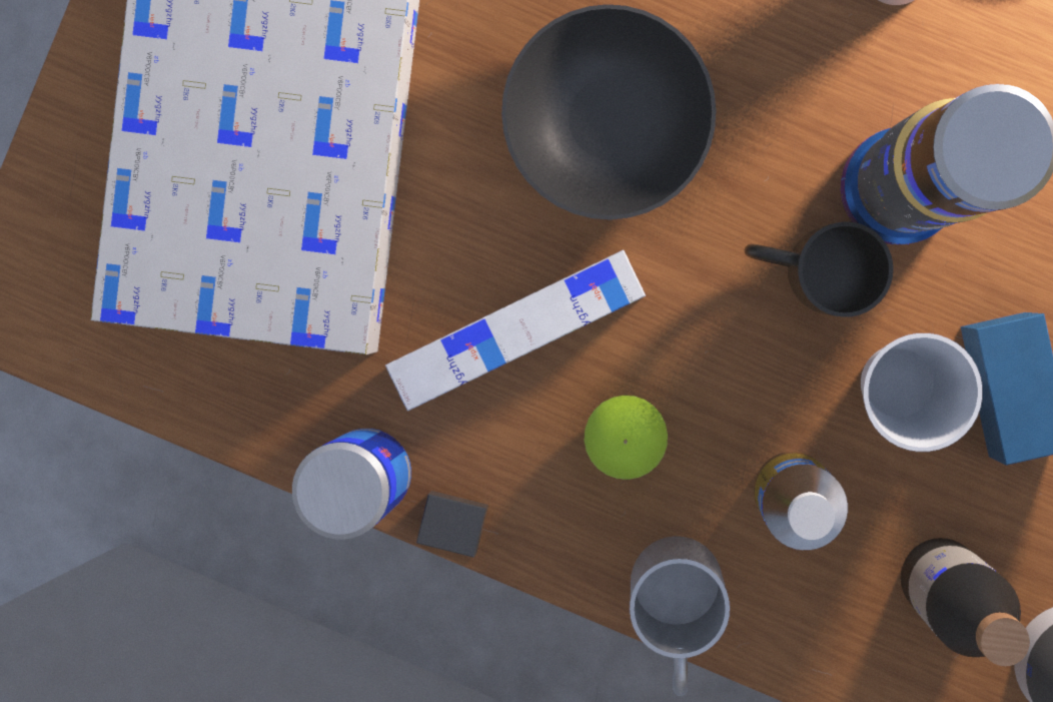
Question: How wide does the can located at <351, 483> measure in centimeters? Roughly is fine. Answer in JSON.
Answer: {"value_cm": 6}

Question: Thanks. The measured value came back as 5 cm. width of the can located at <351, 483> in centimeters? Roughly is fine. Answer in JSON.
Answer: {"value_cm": 5}

